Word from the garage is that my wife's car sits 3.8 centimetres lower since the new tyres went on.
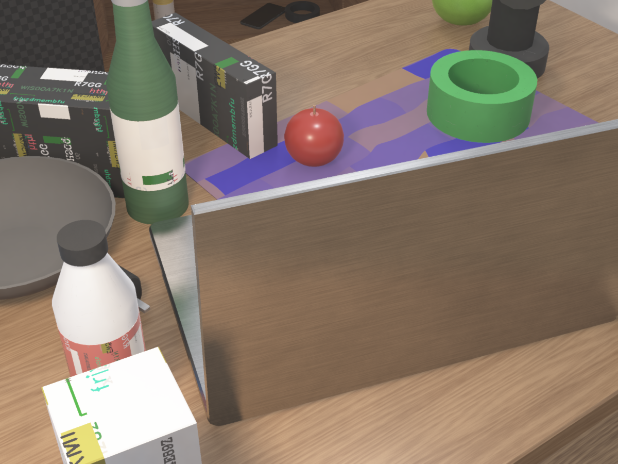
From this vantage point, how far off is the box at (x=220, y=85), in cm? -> 89.9 centimetres
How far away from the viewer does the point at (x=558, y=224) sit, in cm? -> 61.4 centimetres
